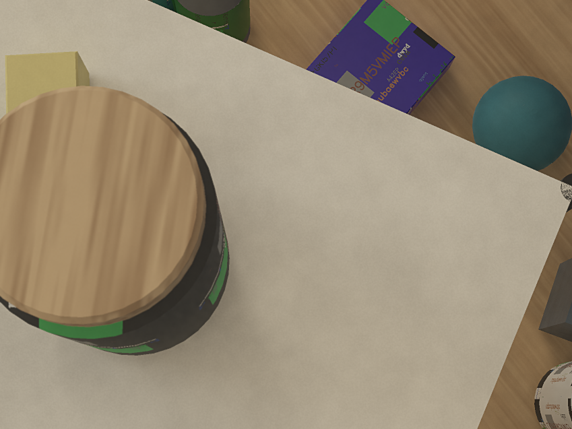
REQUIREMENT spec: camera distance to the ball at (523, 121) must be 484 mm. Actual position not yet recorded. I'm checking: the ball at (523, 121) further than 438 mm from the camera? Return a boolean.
True
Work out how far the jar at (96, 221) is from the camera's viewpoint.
Approximately 312 mm
